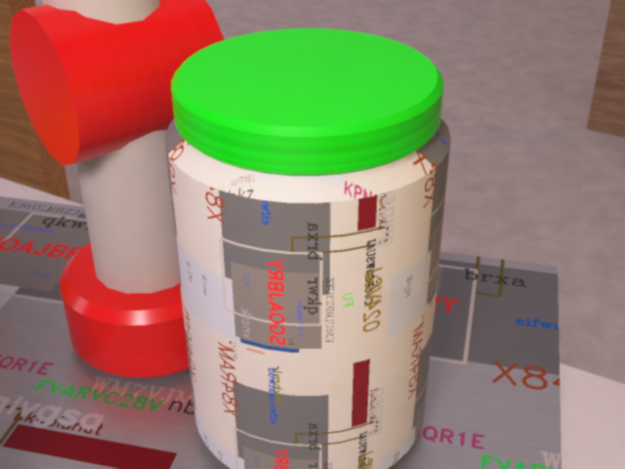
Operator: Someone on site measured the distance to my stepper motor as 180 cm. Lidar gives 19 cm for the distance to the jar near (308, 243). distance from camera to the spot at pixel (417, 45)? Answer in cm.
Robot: ~234.3 cm
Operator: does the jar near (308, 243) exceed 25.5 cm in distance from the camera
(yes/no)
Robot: no
